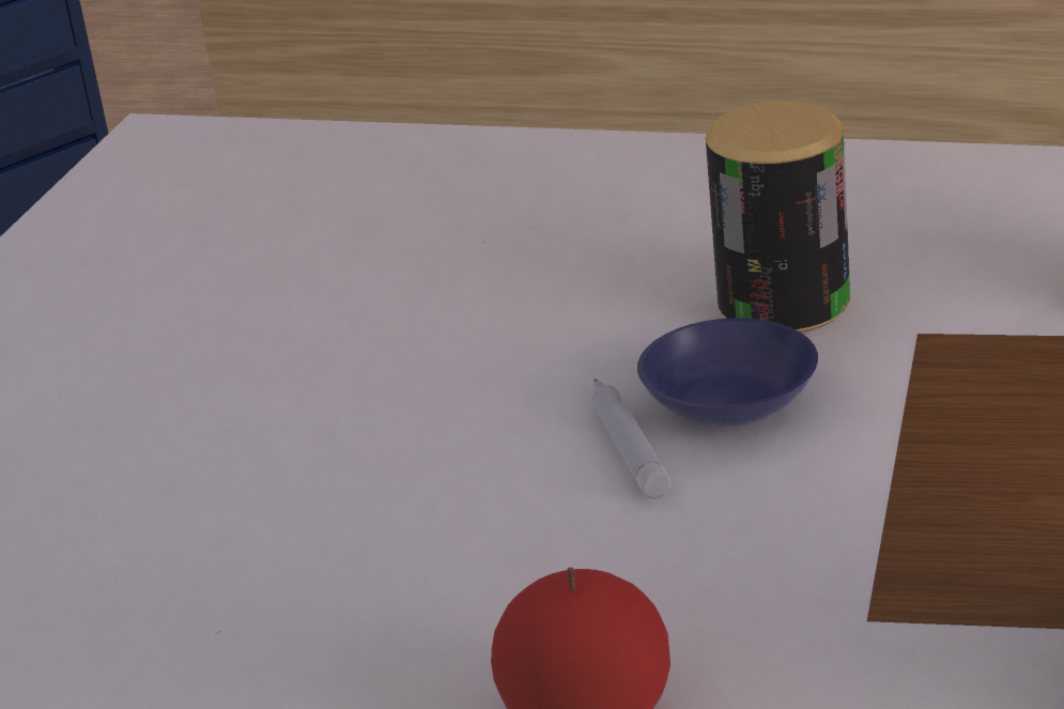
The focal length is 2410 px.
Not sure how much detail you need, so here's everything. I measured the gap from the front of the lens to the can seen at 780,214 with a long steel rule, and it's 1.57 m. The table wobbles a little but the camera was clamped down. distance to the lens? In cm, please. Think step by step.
Depth ≈ 157.0 cm, as given
Answer: 157.0 cm
